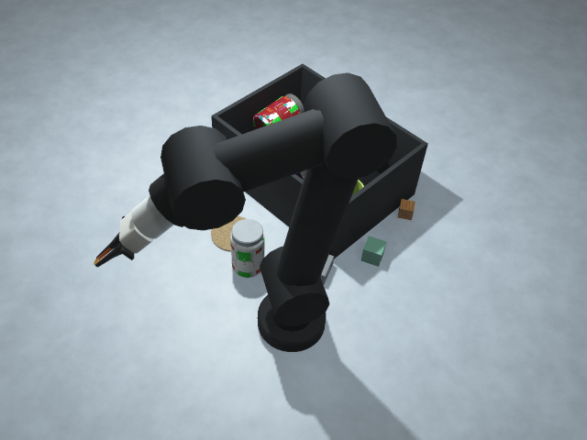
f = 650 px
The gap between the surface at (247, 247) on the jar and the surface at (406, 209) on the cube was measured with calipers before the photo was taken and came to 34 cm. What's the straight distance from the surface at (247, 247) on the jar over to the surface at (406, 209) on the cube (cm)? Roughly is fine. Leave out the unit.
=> 34
